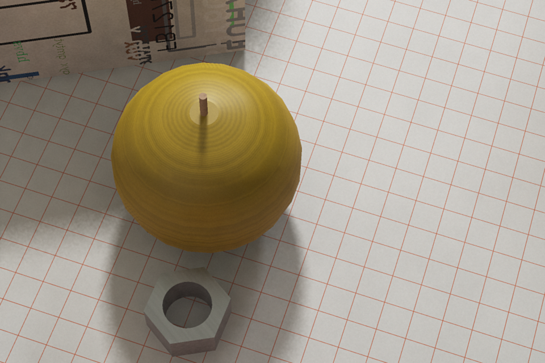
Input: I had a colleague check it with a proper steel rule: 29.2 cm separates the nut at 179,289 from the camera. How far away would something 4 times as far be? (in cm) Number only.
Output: 116.8
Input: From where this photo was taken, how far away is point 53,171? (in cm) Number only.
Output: 31.4
